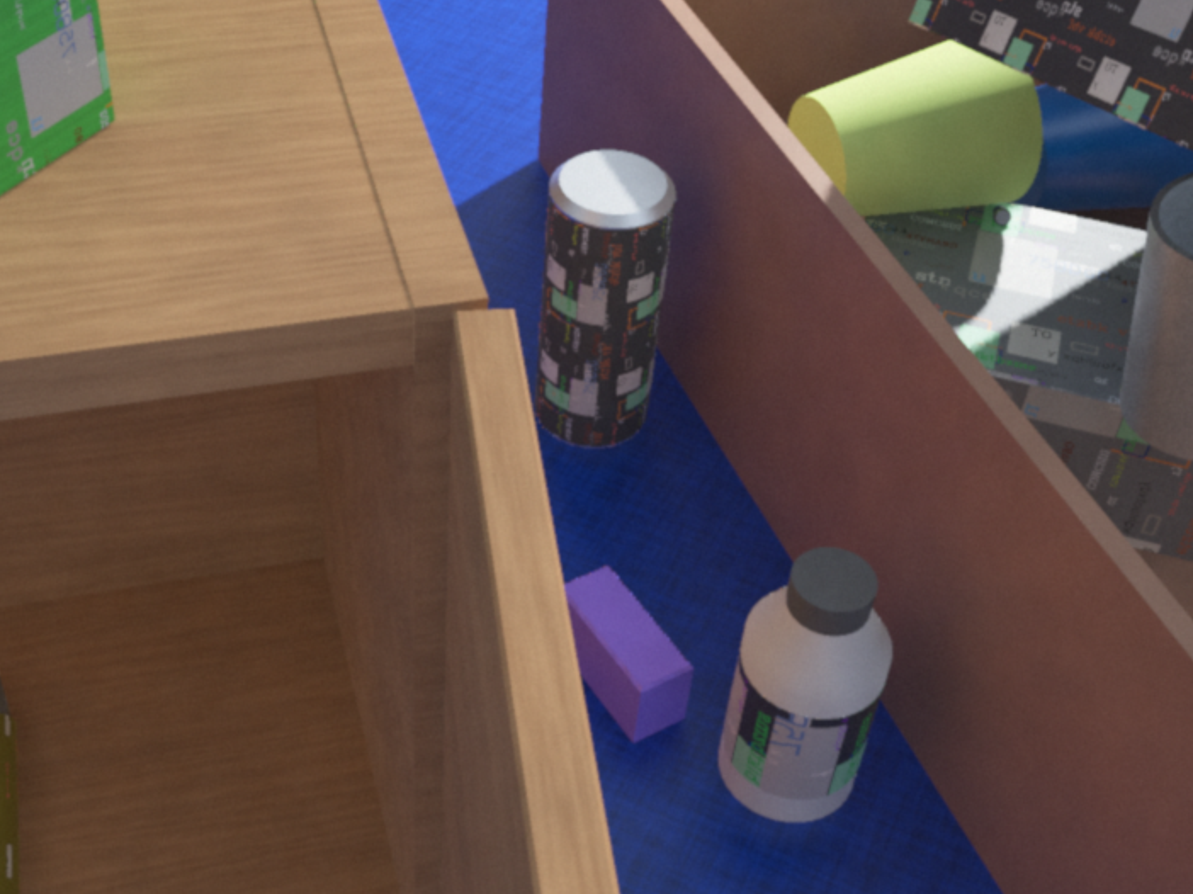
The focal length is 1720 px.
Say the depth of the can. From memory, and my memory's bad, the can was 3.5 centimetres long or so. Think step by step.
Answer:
Physical size ≈ 13.8 cm
Opposite edges: (594, 448), (614, 151)
Apparent size = sqrt((614 - 594)^2 + (448 - 151)^2) = 298 px
Depth = focal length * physical size / apparent size = 1720 * 13.8 / 298 = 79.7 cm
